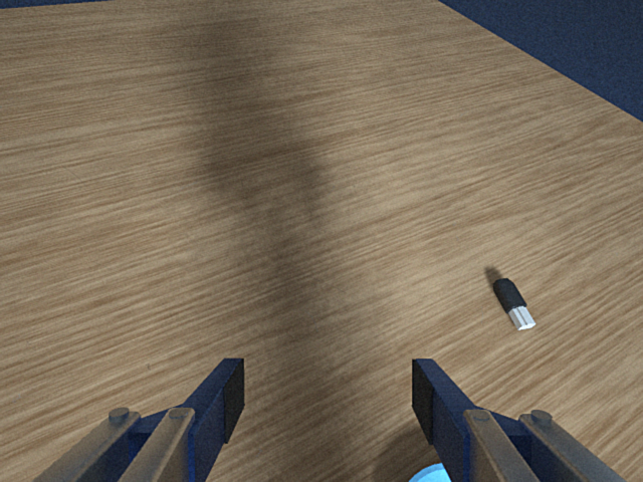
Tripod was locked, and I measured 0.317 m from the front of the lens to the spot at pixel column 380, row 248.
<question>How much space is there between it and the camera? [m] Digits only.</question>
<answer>0.317</answer>
